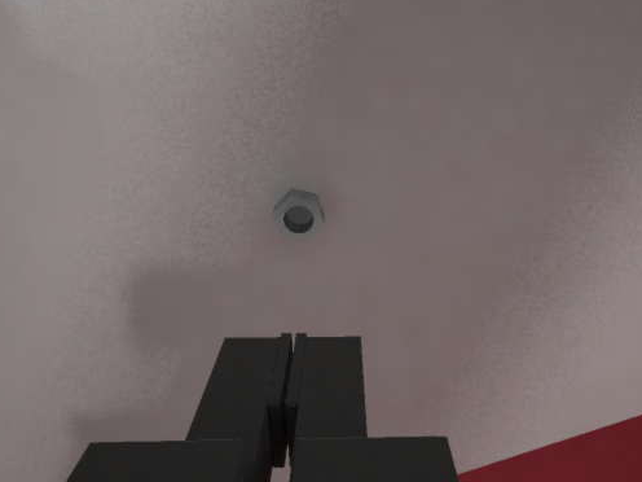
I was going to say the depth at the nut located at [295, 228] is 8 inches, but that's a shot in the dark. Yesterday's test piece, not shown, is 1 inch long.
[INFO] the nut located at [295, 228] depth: 6 inches
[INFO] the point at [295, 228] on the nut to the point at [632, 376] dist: 7 inches
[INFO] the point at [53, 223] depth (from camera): 7 inches
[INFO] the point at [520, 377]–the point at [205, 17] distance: 7 inches
